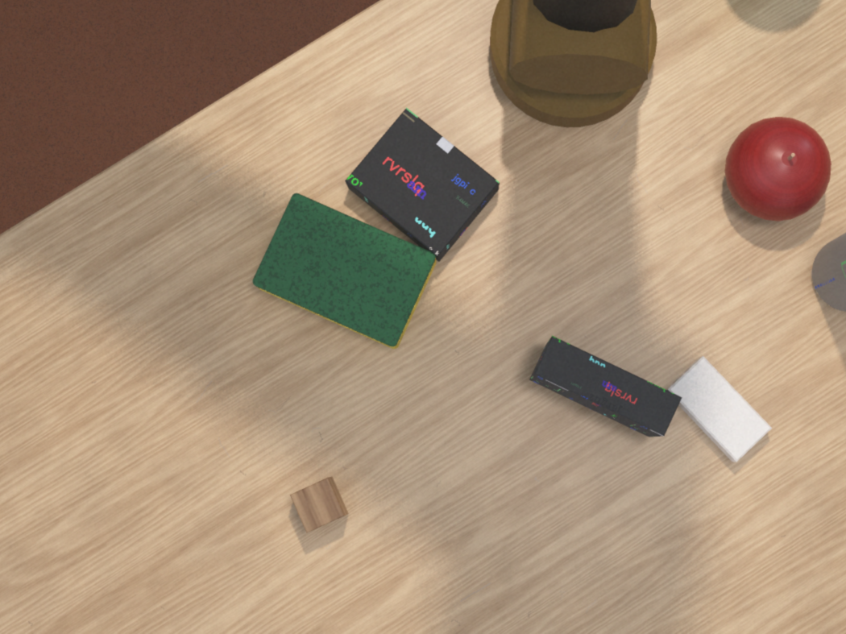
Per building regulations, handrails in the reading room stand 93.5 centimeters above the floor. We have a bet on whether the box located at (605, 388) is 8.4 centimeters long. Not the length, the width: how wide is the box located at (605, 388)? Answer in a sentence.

Edge to edge, the box located at (605, 388) spans 3.2 centimeters.

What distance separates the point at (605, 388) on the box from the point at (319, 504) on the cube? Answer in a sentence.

The distance from the point at (605, 388) on the box to the point at (319, 504) on the cube is 20.8 centimeters.

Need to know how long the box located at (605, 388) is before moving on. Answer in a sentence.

The span of the box located at (605, 388) along its longest direction is 9.3 centimeters.

